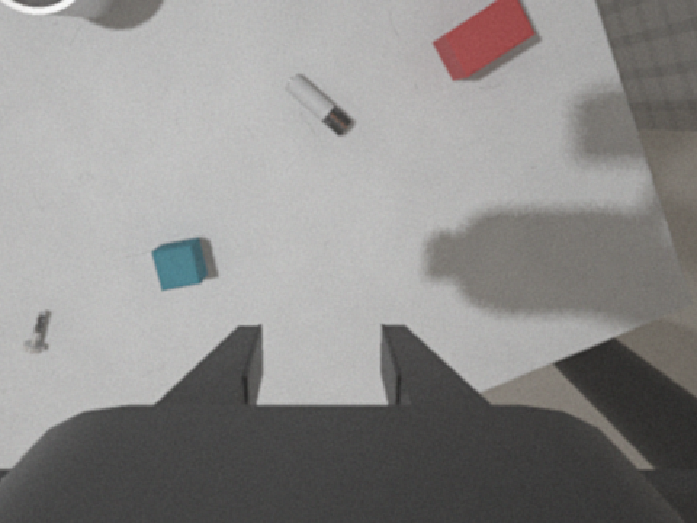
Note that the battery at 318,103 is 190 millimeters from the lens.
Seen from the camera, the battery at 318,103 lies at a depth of 190 millimeters.
